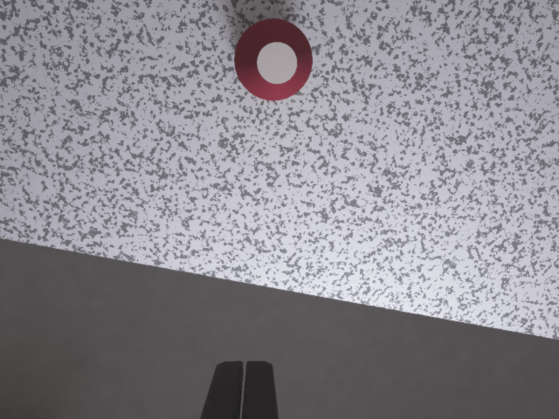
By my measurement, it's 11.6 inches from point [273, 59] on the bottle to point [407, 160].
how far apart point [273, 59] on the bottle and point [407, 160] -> It's 11.6 inches.
